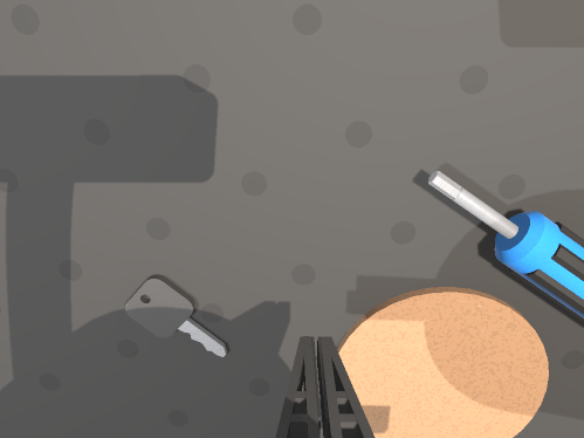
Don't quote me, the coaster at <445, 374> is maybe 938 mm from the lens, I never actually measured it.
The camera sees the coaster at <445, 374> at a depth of 195 mm.
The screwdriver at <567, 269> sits 157 mm from the camera.
